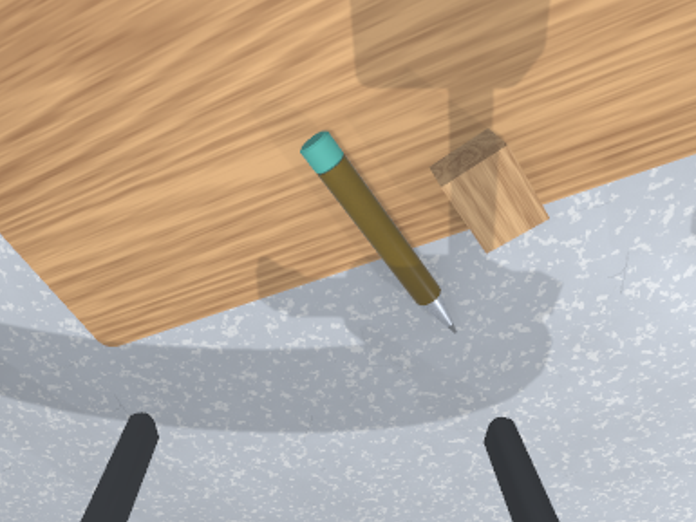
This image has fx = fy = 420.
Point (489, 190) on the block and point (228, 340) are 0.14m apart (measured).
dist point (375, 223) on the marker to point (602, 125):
0.089m
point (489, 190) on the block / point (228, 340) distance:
0.14m
